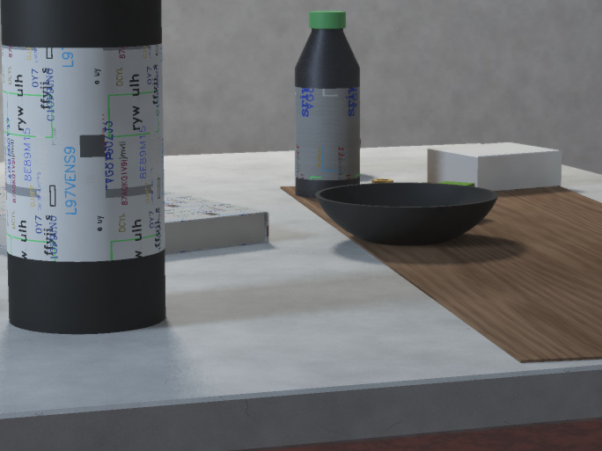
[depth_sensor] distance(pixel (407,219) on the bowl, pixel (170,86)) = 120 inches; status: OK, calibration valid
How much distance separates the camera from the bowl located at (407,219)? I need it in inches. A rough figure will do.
46 inches from the camera.
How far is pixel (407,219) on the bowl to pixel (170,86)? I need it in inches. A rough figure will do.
That's given as 120 inches.
